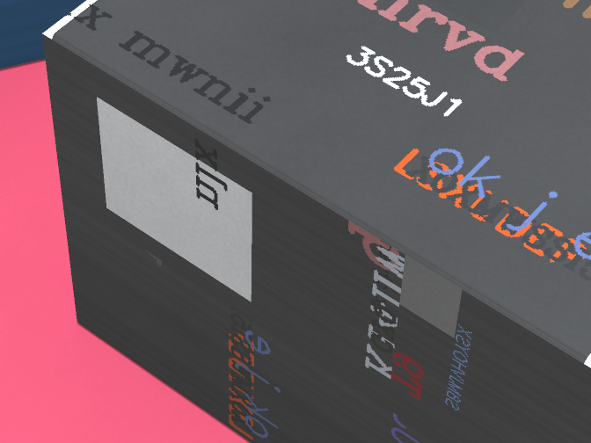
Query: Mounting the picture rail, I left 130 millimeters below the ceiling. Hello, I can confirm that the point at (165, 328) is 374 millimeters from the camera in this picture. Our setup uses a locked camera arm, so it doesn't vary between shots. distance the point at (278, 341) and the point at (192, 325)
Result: 27 millimeters
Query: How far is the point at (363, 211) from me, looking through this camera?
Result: 303 millimeters
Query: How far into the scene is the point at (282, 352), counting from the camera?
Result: 347 millimeters
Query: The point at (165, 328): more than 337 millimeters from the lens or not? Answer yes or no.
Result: yes
